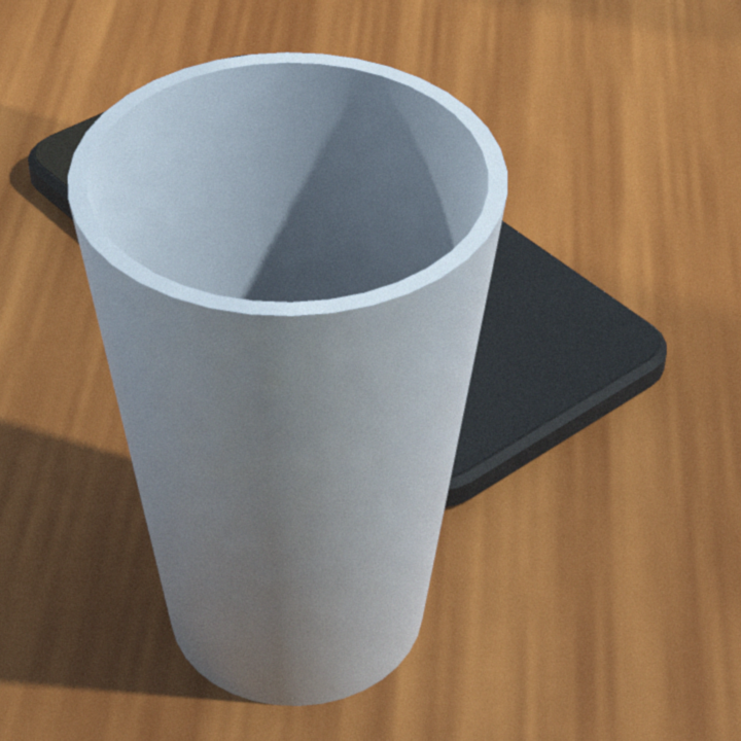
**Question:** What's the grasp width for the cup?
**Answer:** approximately 60 millimeters

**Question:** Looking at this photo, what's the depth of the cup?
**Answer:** approximately 300 millimeters

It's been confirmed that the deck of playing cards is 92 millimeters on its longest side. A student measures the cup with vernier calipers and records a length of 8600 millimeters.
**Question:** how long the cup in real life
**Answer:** 8600 millimeters can't be right. It looks like about 114 millimeters.

